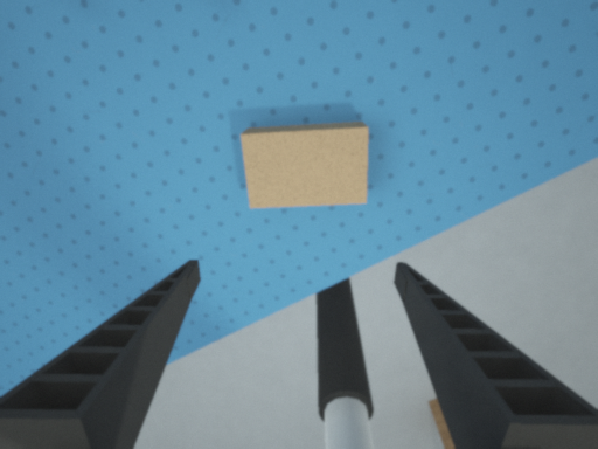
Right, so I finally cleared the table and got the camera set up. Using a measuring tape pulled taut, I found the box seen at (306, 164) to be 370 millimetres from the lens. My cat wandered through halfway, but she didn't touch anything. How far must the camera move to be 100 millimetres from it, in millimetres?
270 millimetres
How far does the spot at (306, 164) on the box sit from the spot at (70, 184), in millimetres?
roughly 308 millimetres
